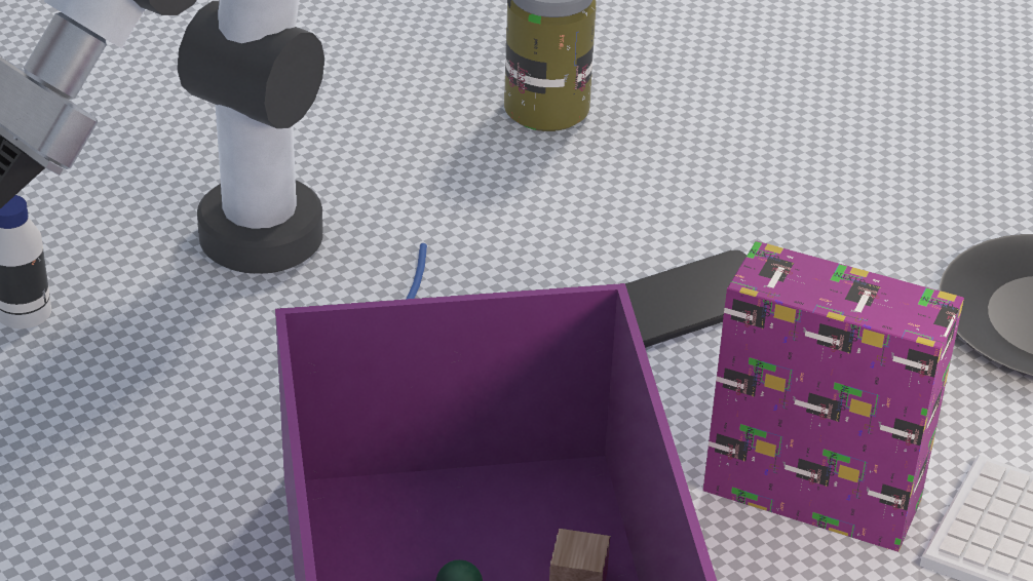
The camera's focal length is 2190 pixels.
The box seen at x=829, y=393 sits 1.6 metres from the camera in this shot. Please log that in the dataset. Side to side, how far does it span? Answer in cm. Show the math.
Depth = 160.0 cm, as given
Edges: (718, 366), (935, 426)
Apparent span = sqrt((935 - 718)^2 + (426 - 366)^2) = 225 px
Real span = depth * apparent span / focal length = 160.0 * 225 / 2190 = 16.4 cm
